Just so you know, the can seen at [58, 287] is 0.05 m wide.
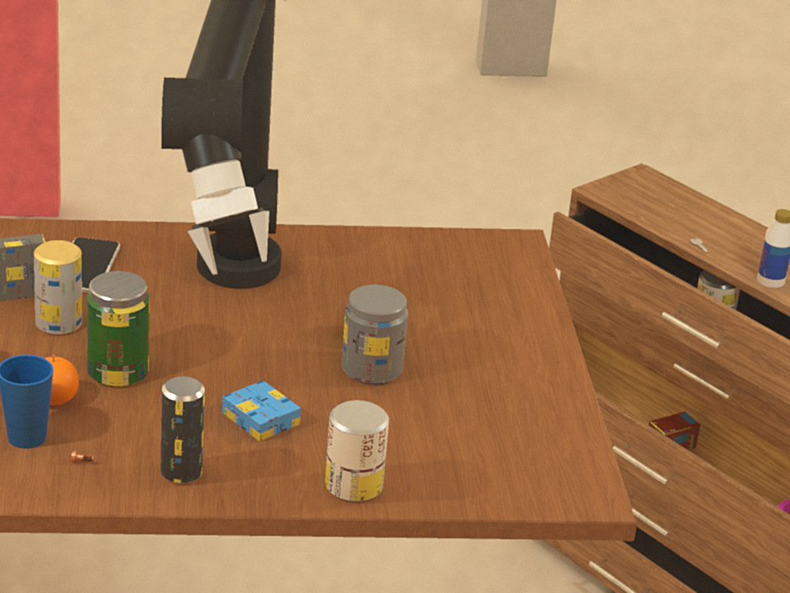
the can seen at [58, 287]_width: 0.05 m
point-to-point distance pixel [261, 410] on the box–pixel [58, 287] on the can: 0.28 m
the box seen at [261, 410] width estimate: 0.07 m
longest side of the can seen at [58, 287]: 0.1 m
